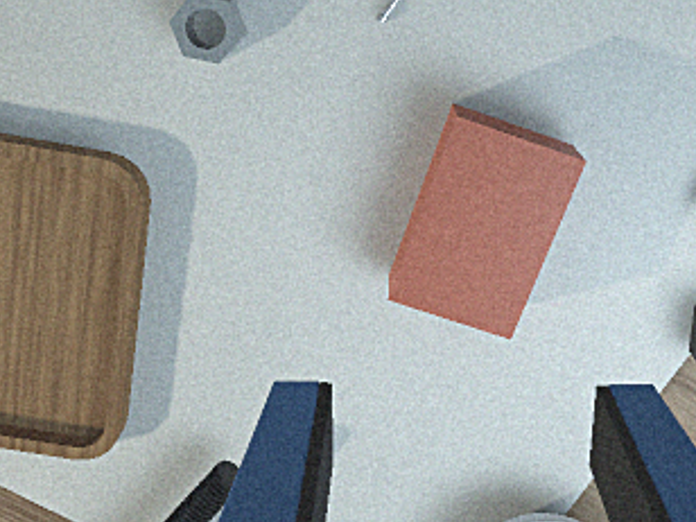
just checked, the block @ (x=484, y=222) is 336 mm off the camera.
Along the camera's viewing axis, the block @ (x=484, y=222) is 336 mm out.
